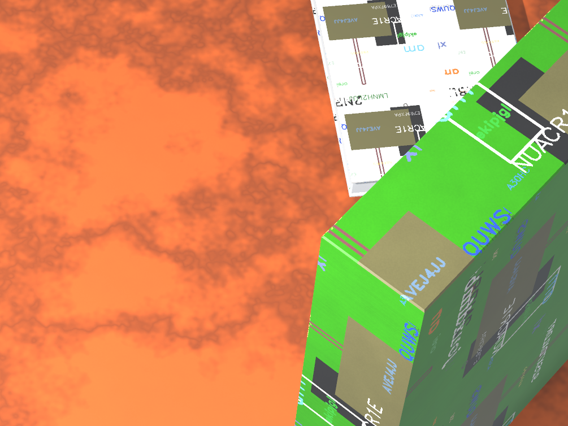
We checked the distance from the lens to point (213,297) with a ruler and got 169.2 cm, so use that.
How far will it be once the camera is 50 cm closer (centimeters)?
119.2

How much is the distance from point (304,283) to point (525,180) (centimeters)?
42

